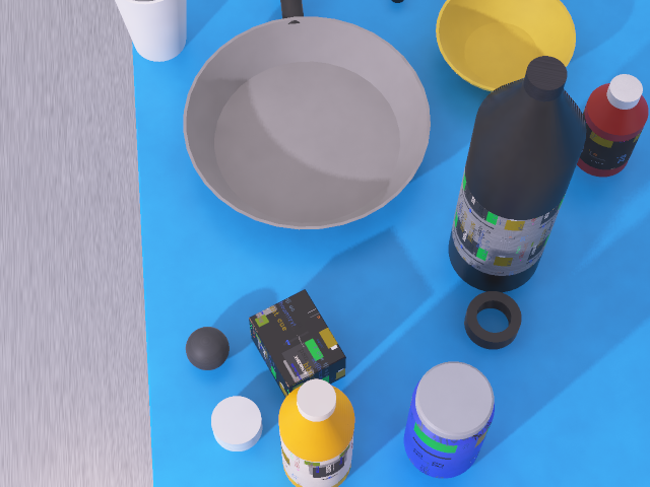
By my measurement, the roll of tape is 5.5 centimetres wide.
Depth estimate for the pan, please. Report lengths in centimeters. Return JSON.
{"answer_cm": 138}
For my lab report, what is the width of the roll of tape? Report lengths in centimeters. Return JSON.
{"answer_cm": 5.5}
